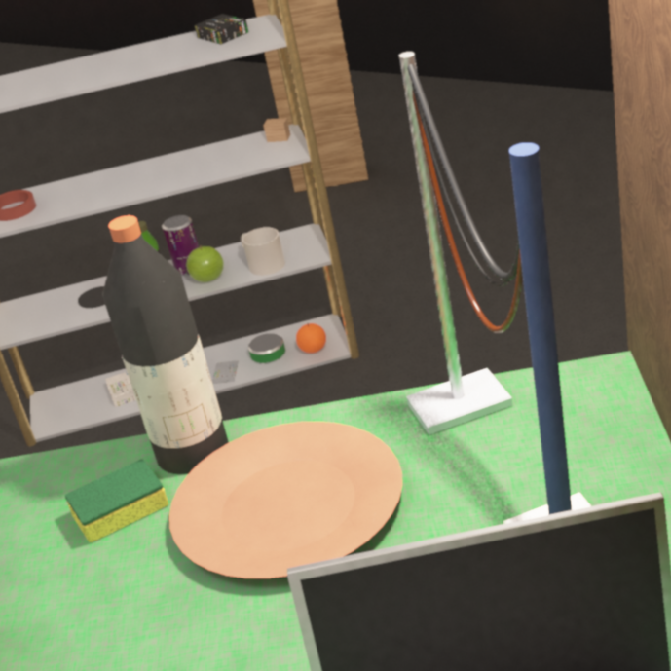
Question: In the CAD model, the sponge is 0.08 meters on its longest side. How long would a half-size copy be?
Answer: 0.04 meters.

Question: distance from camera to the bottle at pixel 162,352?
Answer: 1.11 meters.

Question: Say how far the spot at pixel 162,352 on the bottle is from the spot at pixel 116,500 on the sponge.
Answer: 0.14 meters.

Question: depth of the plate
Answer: 1.13 meters.

